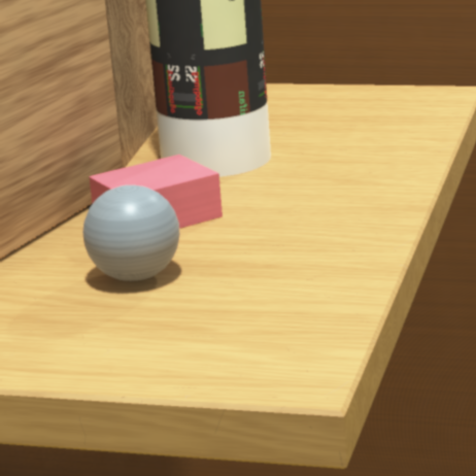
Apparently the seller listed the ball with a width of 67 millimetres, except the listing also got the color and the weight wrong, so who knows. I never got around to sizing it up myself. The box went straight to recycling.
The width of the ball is 52 millimetres.
